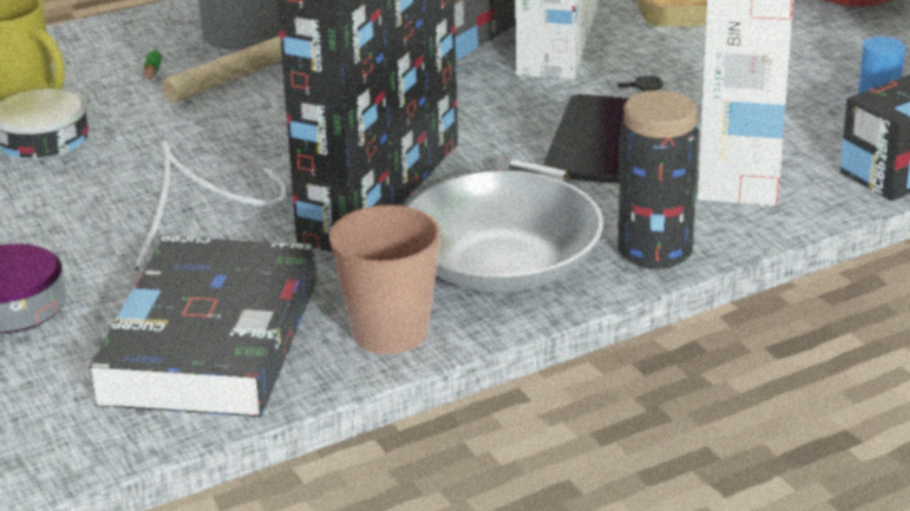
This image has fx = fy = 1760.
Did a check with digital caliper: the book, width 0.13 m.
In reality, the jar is 0.06 m wide.
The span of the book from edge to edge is 0.13 m.
